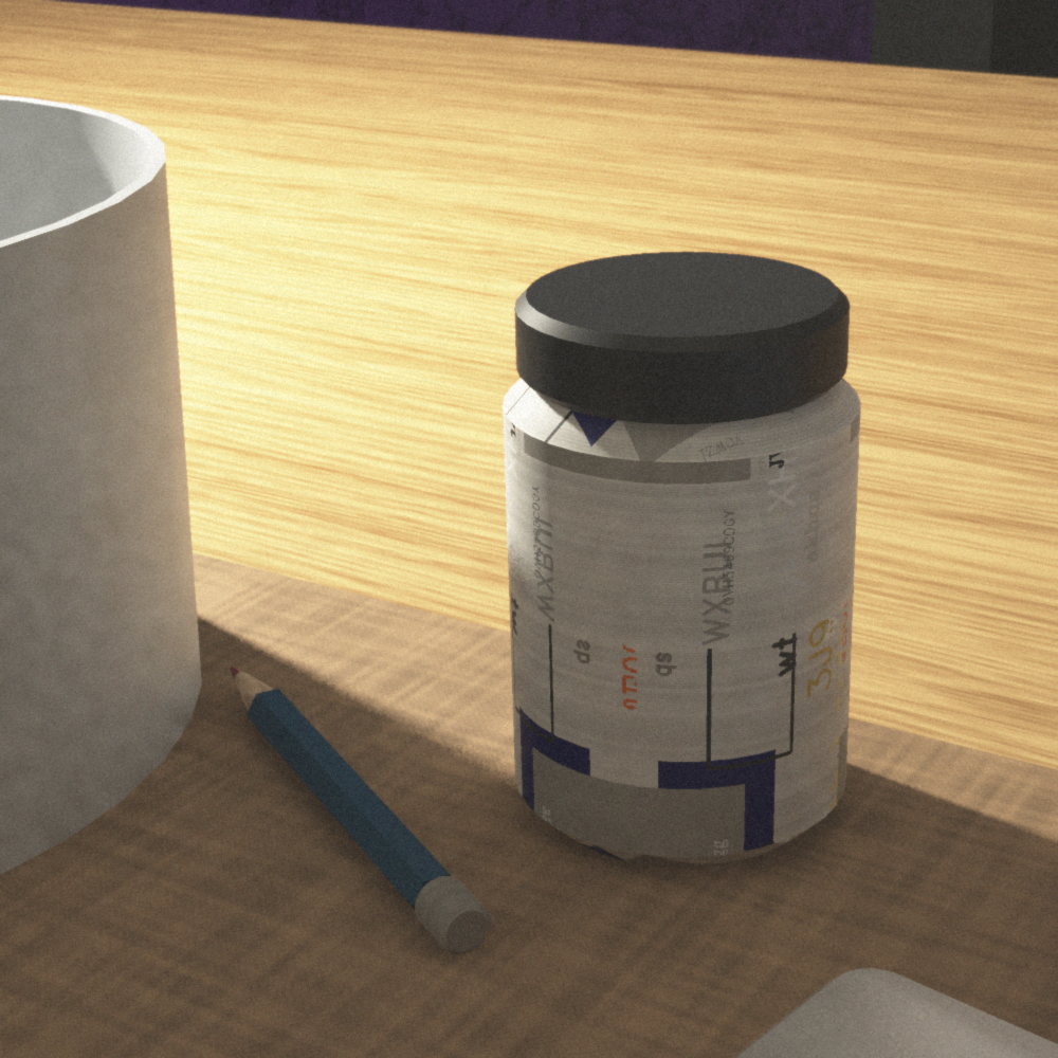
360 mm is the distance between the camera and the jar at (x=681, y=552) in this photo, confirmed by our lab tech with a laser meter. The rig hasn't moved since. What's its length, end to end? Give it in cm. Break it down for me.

Distance = 36.0 cm (as stated)
Edge pixels: (681, 252), (681, 867)
Apparent size = 867 - 252 = 615 px
Focal length ≈ 2010 px
Physical size = distance × apparent size / focal length = 36.0 × 615 / 2010 = 11.0 cm
